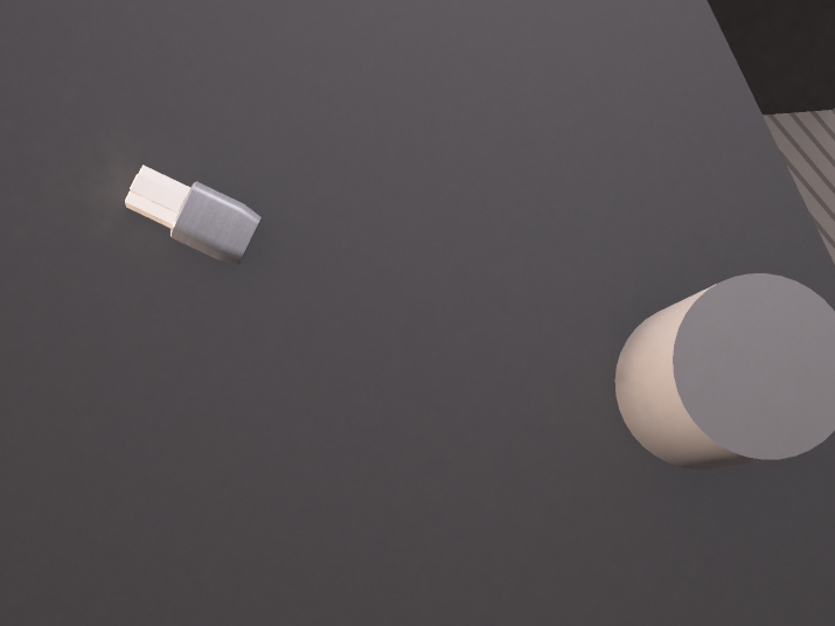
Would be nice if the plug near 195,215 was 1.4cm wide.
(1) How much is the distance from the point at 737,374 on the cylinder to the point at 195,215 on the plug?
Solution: roughly 14.9cm
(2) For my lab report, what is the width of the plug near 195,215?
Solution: roughly 1.6cm
